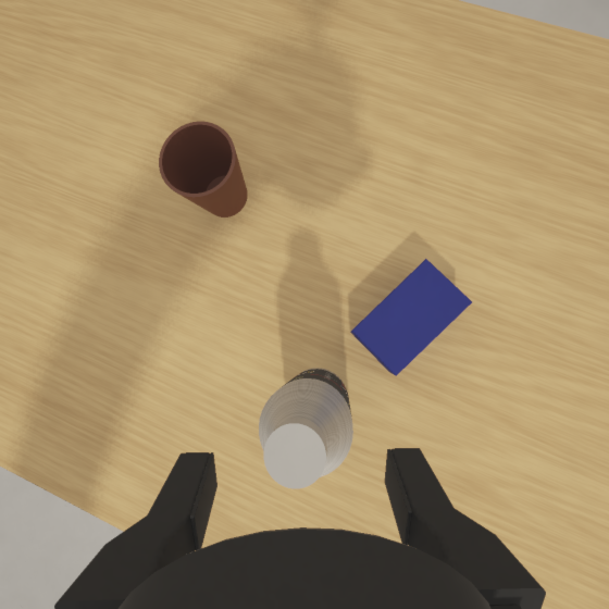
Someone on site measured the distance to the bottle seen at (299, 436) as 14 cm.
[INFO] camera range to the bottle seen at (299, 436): 14 cm
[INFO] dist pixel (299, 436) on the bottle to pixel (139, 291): 22.3 cm
